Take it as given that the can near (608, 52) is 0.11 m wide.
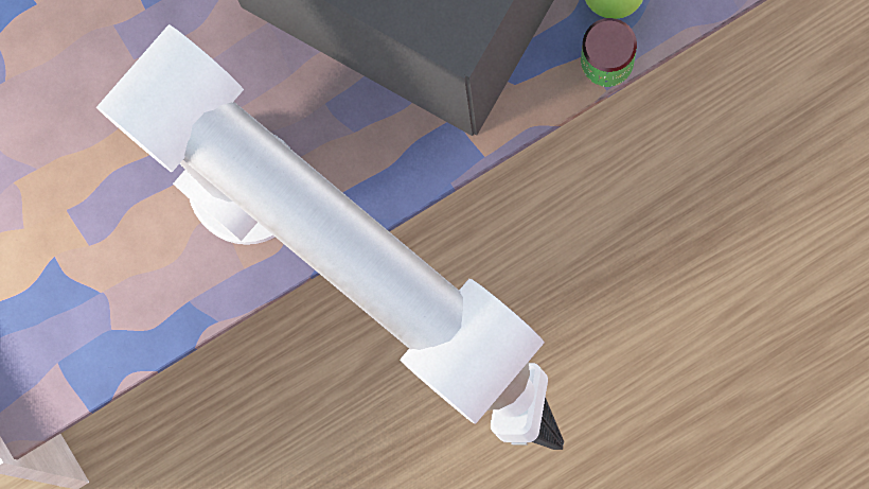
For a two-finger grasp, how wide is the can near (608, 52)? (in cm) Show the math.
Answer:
Physical span = 11.0 cm (given)
Answer: 11.0 cm
